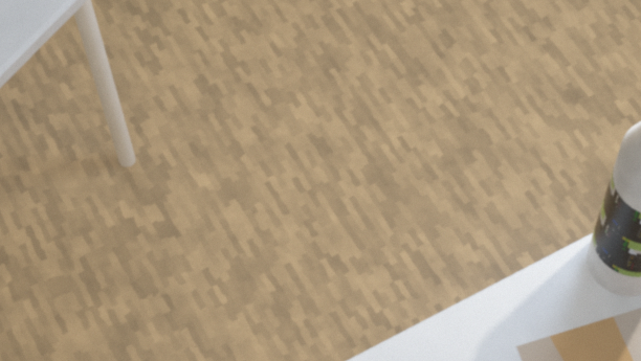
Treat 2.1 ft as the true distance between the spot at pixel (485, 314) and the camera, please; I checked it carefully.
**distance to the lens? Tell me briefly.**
2.1 ft, going by the figure you gave.

